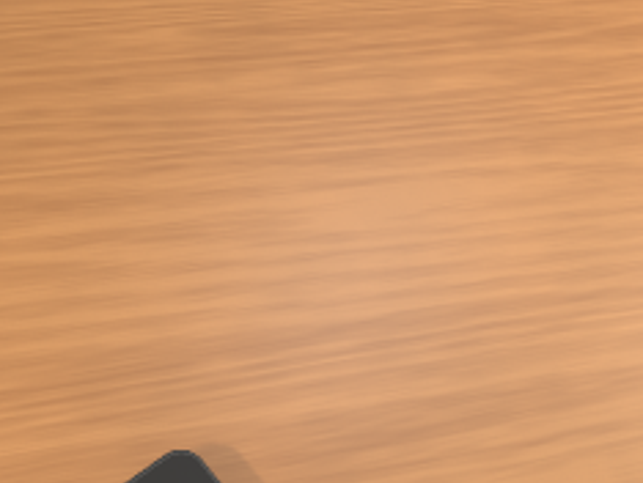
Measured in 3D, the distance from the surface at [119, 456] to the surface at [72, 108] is 16.8 cm.
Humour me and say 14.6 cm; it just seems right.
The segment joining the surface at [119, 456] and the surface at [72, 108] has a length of 16.8 cm.
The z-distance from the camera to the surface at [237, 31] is 42.2 cm.
